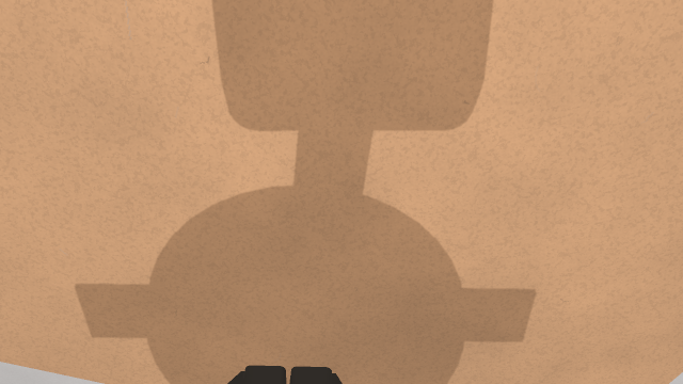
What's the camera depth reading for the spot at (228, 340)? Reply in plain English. 0.186 metres.
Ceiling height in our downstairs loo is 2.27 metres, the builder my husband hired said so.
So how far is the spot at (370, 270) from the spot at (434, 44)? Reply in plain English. About 0.071 metres, straight-line.
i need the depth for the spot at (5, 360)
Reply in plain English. Around 0.191 metres.
